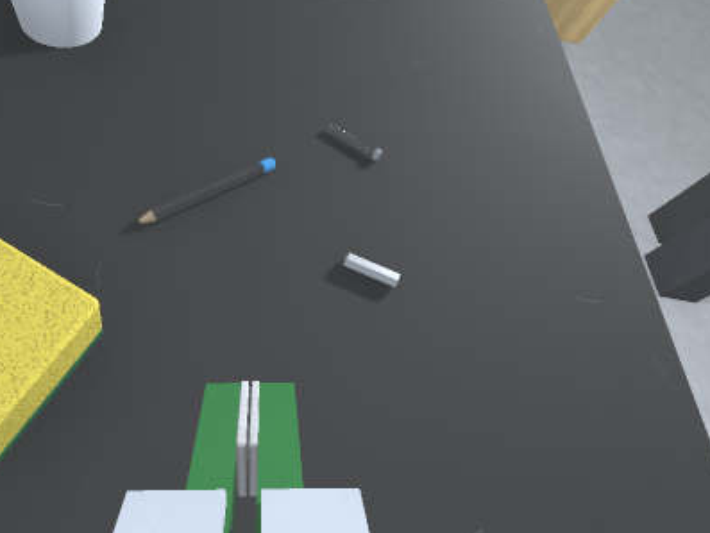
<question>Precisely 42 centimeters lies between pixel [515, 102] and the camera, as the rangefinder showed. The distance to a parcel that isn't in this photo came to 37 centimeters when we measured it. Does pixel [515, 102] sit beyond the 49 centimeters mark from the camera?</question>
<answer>No</answer>
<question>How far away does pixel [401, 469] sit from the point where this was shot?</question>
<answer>25.2 centimeters</answer>
